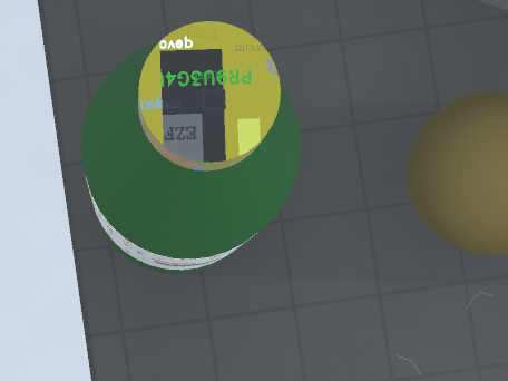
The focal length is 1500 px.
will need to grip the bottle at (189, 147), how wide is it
Probably around 59 mm.
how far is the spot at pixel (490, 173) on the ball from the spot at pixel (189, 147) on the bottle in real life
205 mm or so.
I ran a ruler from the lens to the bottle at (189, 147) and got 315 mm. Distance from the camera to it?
No need to estimate: it's 315 mm.
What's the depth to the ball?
490 mm from the camera.
